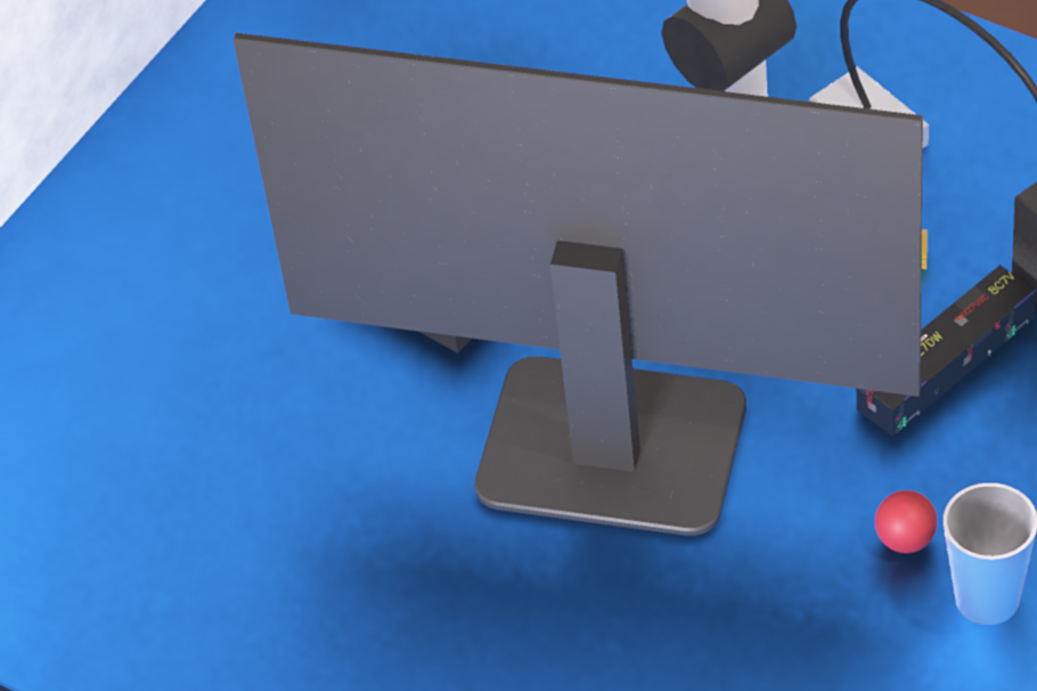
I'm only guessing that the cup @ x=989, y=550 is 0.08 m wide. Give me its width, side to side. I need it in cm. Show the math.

Depth ~ 295.6 cm
Edge pixels: (948, 554), (1029, 554)
Span in pixels = 1029 - 948 = 81 px
Focal length ~ 3570 px
True span = depth * span in pixels / focal length = 295.6 * 81 / 3570 = 6.7 cm
